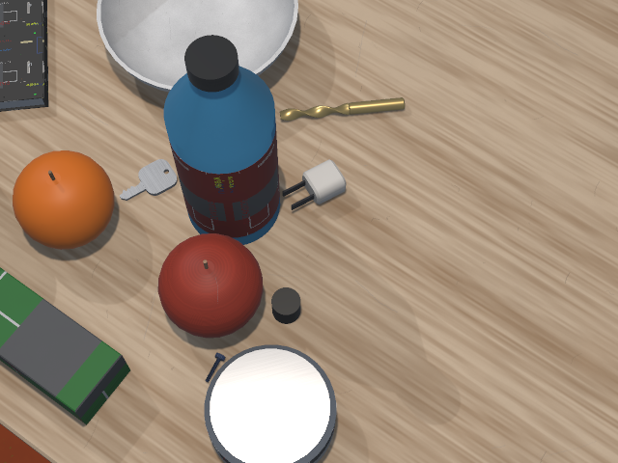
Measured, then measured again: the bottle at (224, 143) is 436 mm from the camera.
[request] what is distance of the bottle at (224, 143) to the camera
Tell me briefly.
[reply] The stated value is 436 mm.
